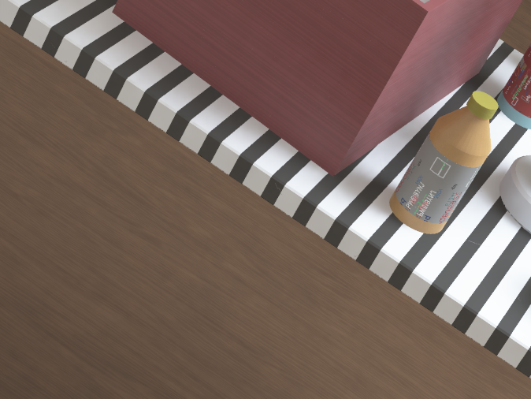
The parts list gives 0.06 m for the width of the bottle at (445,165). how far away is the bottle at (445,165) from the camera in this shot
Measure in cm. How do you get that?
True size ≈ 6.0 cm (your figure)
Endpoints: (422, 144), (474, 176)
Size in the image = sqrt((474 - 422)^2 + (176 - 144)^2) = 61 px
Focal length ≈ 1940 px
Distance from the camera = focal length * true size / size in the image = 1940 * 6.0 / 61 = 190.8 cm
